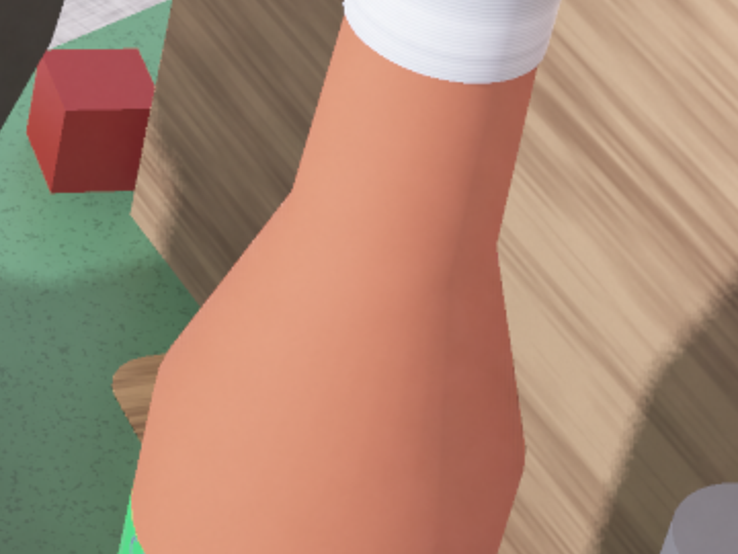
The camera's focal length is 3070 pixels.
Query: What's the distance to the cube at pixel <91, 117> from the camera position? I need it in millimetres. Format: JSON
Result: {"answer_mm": 738}
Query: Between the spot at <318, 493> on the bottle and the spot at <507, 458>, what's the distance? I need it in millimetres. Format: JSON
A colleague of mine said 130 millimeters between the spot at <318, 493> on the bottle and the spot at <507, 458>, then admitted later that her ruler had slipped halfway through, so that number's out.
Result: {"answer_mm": 34}
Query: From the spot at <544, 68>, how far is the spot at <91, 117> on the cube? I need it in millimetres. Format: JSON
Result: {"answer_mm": 180}
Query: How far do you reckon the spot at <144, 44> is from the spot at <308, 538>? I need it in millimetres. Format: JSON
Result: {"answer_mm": 363}
